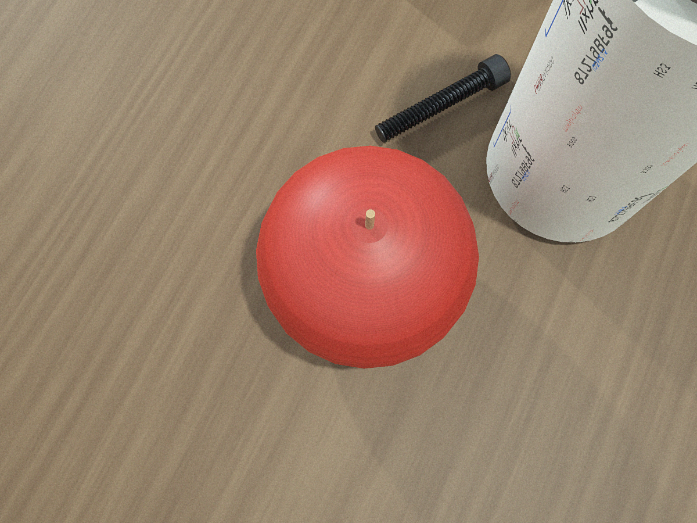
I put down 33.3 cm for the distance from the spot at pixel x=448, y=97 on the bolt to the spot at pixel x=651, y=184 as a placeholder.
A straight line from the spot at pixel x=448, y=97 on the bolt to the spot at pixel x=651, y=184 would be 9.4 cm long.
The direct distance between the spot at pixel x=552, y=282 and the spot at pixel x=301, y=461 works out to 11.4 cm.
